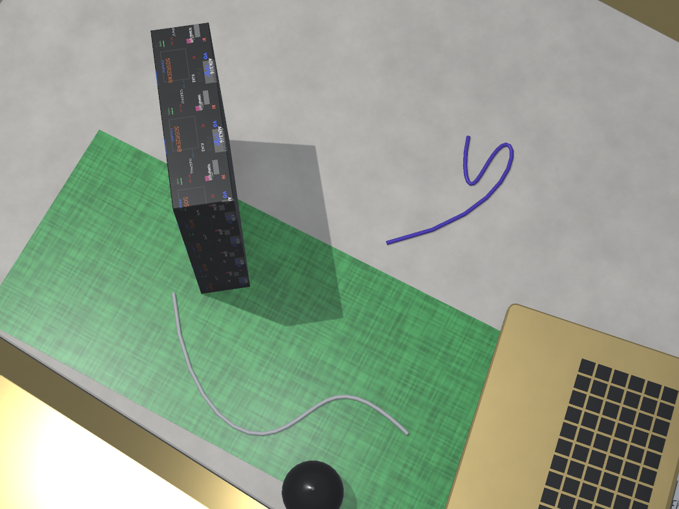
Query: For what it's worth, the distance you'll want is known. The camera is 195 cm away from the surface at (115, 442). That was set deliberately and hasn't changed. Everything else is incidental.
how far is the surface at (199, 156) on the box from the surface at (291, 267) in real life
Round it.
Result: roughly 30 cm
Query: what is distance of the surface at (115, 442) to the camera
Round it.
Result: 195 cm
